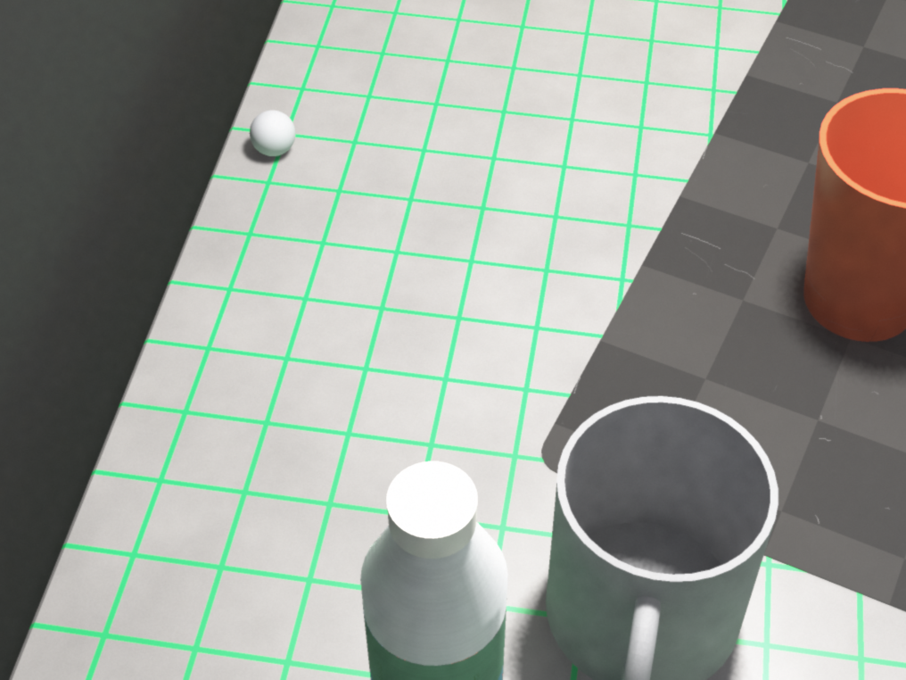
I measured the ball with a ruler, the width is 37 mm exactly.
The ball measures 37 mm across.
